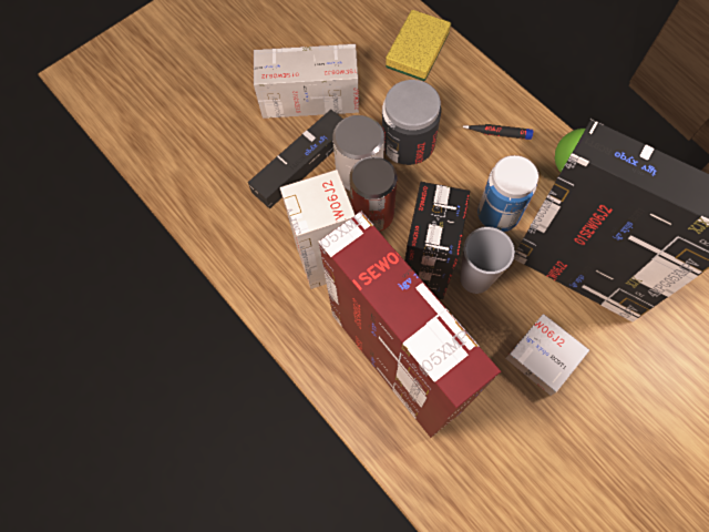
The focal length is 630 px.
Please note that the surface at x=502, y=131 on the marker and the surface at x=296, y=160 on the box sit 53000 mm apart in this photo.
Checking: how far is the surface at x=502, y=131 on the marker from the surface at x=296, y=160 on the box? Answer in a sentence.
53000 mm can't be right. It looks like about 333 mm.
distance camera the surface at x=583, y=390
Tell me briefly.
Somewhere near 879 mm.
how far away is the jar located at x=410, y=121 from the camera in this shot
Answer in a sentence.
The jar located at x=410, y=121 sits about 910 mm away.
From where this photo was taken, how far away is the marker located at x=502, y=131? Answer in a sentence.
That's 1014 mm.
